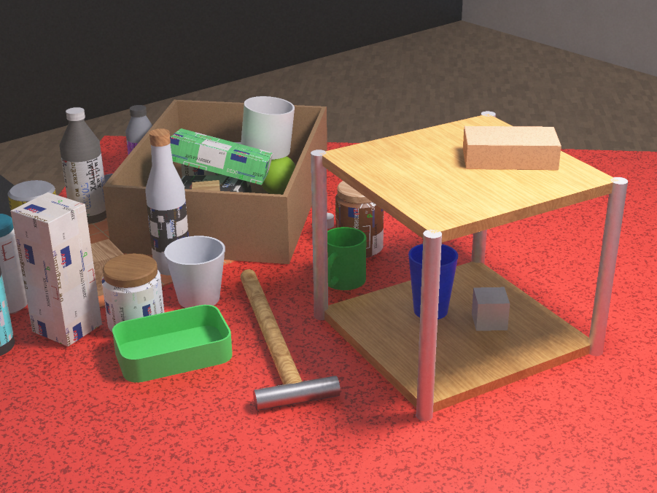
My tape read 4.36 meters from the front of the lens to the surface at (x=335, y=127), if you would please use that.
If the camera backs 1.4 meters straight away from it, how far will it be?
5.76 meters

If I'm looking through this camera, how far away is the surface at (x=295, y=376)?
1.31 meters

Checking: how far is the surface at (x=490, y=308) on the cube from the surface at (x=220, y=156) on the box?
0.55 meters

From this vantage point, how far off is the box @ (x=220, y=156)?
1.69 meters

